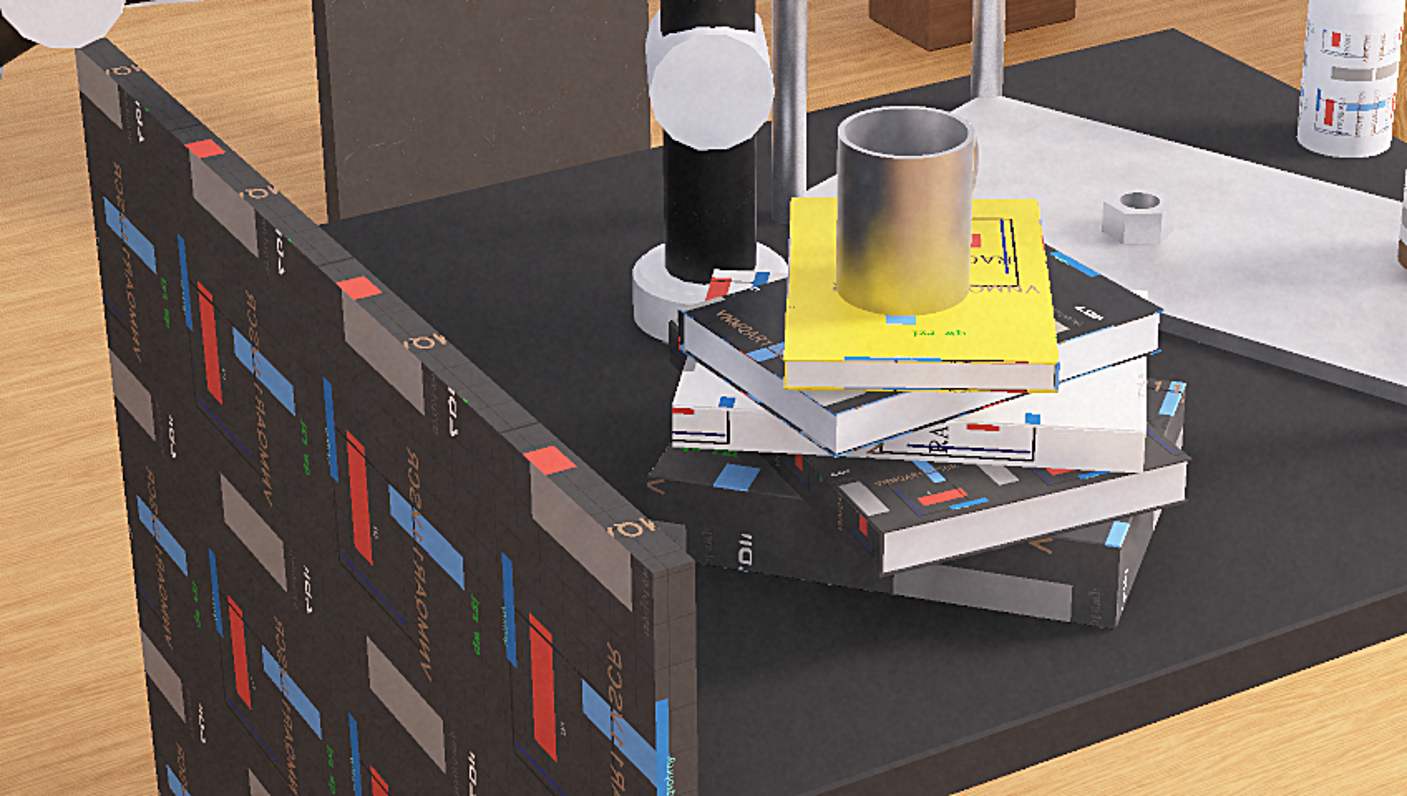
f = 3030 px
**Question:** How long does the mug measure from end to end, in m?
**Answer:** roughly 0.11 metres

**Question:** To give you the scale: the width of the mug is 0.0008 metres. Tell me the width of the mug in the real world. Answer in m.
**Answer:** Roughly 0.07 metres. The 0.0008 metres figure must have the wrong number or unit.

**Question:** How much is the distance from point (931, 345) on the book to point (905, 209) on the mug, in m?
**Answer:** roughly 0.07 metres

